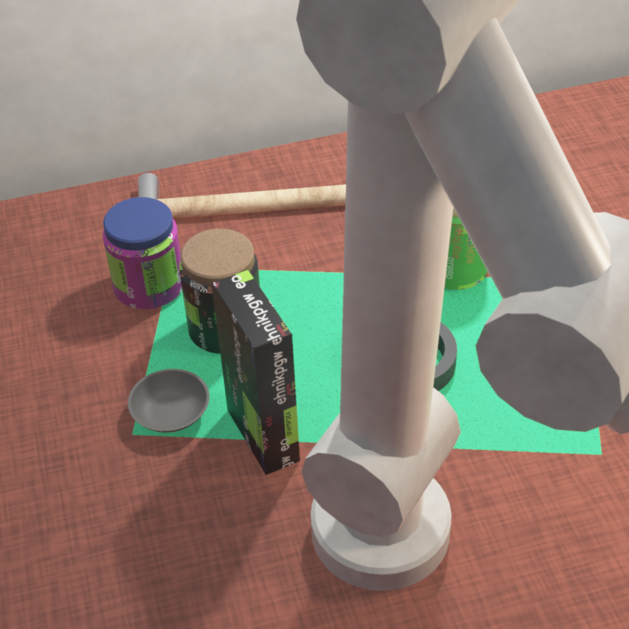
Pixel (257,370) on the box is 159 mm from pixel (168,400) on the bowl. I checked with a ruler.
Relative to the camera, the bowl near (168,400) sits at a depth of 974 mm.
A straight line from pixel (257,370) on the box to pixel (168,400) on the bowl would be 159 mm long.
